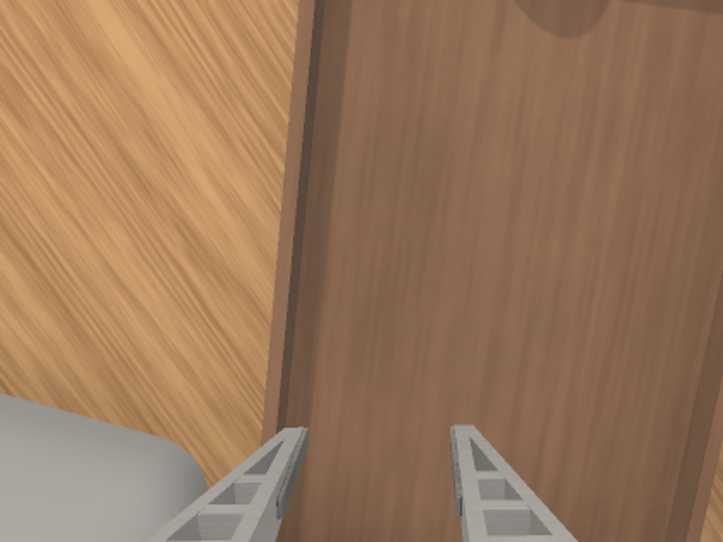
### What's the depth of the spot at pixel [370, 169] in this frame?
24 centimeters

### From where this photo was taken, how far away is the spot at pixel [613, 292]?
23.8 centimeters

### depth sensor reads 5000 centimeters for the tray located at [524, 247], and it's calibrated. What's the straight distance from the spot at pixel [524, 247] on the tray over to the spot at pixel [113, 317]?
15.5 centimeters

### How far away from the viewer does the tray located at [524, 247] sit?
5000 centimeters can't be right. It looks like about 23.8 centimeters.

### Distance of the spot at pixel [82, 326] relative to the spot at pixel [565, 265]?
18.1 centimeters

